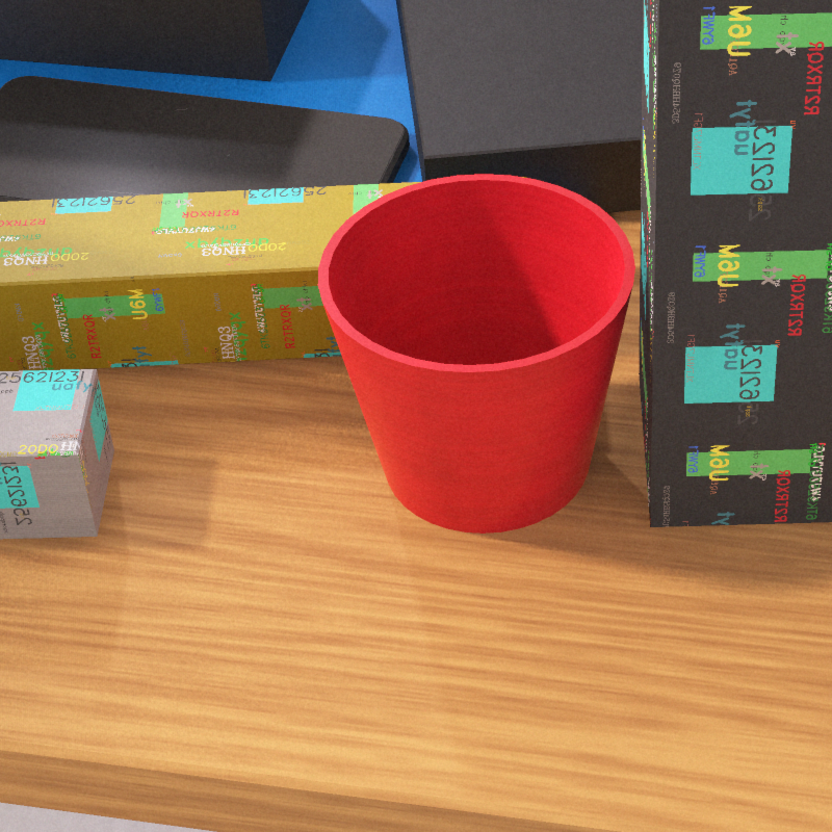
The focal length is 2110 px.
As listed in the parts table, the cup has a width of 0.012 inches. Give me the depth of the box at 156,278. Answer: around 26.2 inches
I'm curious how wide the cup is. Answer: That 0.012 inches doesn't fit this picture. I'd estimate 3.3 inches.
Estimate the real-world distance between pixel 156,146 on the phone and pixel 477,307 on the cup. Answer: around 6.8 inches
